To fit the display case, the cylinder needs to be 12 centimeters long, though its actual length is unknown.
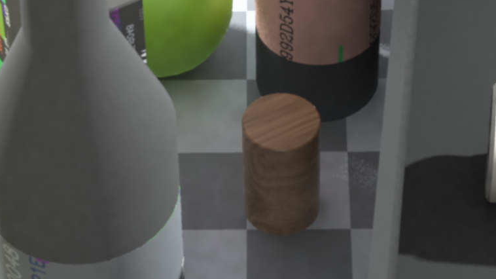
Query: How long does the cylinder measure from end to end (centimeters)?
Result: About 6.8 cm, I think.
